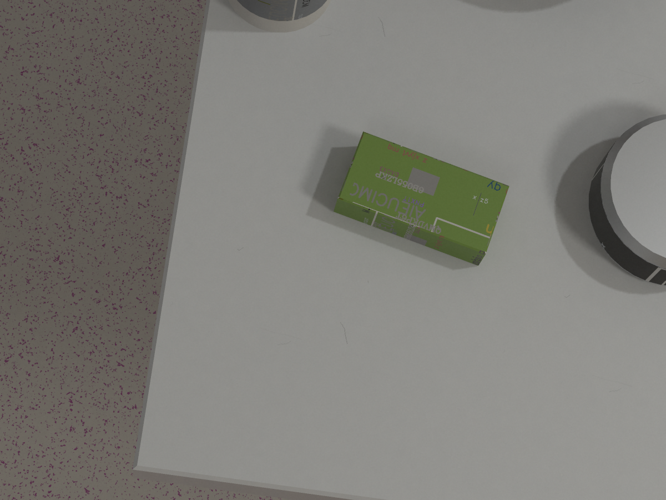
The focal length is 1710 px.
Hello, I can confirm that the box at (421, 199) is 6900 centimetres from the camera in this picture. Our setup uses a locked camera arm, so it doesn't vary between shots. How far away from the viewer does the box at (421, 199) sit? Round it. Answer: Roughly 87 centimetres. The 6900 centimetres figure must have the wrong number or unit.
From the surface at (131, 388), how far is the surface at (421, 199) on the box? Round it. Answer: 96 centimetres
